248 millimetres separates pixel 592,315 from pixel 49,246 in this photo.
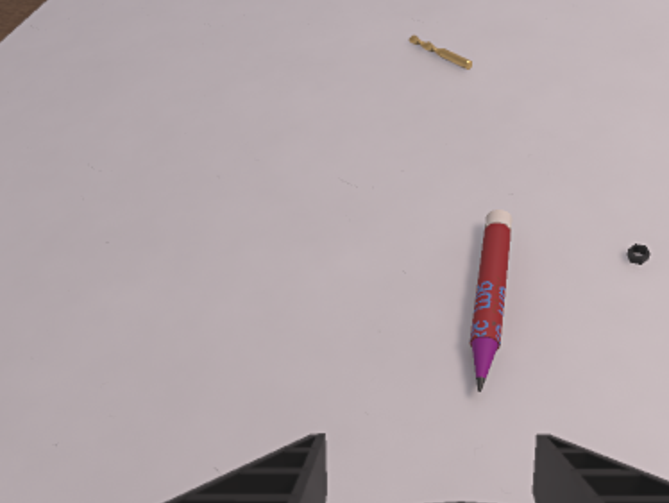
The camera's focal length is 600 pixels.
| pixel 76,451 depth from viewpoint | 217 millimetres. |
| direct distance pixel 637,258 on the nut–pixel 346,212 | 123 millimetres. |
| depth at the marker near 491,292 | 210 millimetres. |
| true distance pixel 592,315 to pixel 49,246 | 248 millimetres. |
